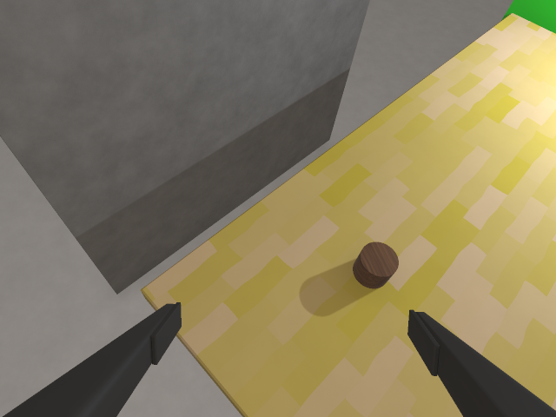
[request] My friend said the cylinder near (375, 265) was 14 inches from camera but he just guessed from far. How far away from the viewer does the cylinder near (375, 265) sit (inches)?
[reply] 15.4
